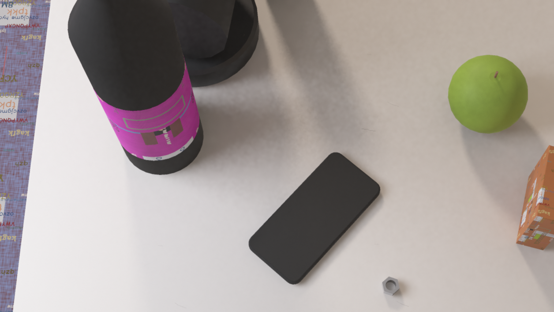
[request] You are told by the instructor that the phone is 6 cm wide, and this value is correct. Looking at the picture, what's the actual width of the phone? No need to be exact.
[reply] The true width of the phone is 6 cm.
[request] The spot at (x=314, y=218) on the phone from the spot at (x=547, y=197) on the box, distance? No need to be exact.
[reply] The vector from the spot at (x=314, y=218) on the phone to the spot at (x=547, y=197) on the box has a length of 20 cm.
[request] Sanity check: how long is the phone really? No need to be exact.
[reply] Along its longest axis, the phone measures 12 cm.
